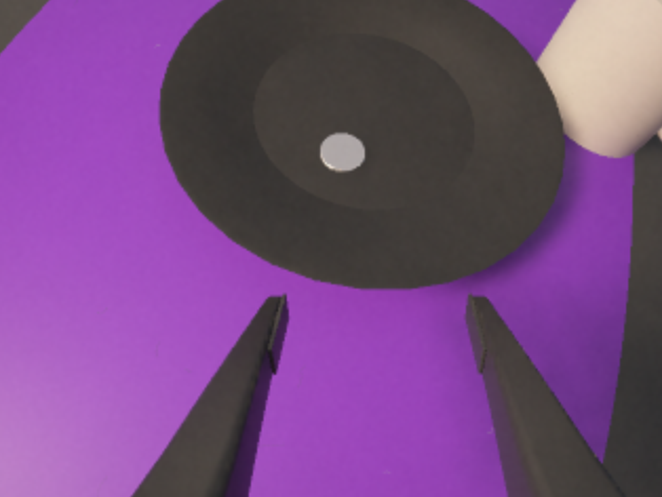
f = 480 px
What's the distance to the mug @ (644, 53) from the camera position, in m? It's 0.171 meters away.
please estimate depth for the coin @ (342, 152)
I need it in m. Around 0.212 meters.
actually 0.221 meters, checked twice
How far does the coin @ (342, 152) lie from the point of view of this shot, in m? You said it's 0.221 meters.
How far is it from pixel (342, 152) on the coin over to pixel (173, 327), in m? Straight line: 0.11 meters.
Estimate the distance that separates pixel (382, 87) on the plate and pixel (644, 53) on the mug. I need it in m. I get 0.136 meters.
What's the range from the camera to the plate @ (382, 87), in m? It's 0.242 meters away.
